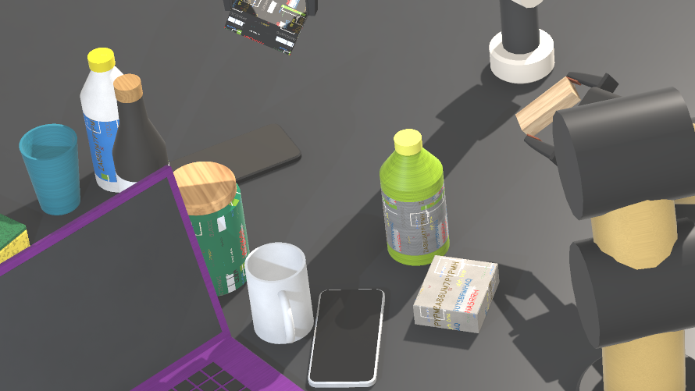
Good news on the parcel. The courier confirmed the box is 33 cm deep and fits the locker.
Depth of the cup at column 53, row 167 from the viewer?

316 cm

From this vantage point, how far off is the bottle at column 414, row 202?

303 cm

